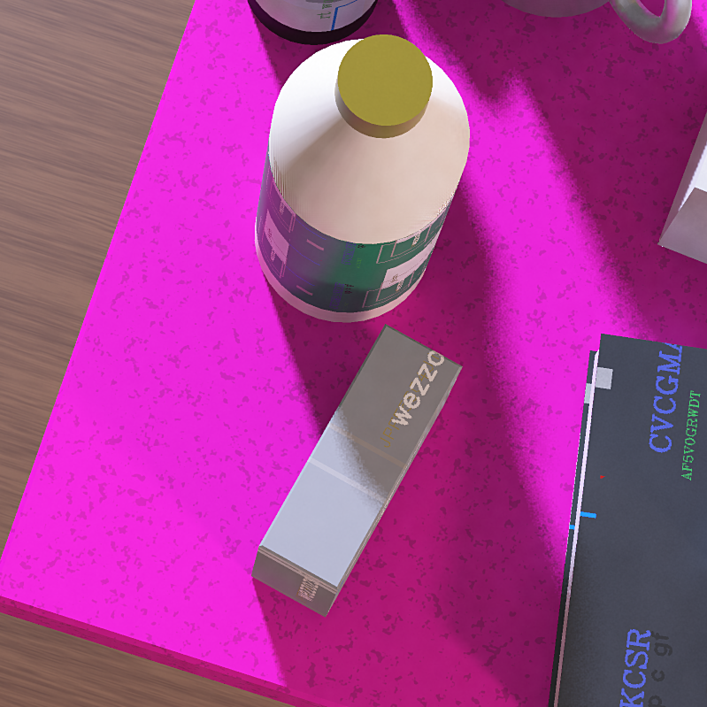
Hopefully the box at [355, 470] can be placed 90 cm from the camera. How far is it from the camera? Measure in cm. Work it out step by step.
True size ≈ 3.1 cm
Opposite edges: (315, 448), (395, 492)
Size in the image = sqrt((395 - 315)^2 + (492 - 448)^2) = 91 px
Focal length ≈ 3000 px
Depth = focal length * true size / size in the image = 3000 * 3.1 / 91 = 102.2 cm
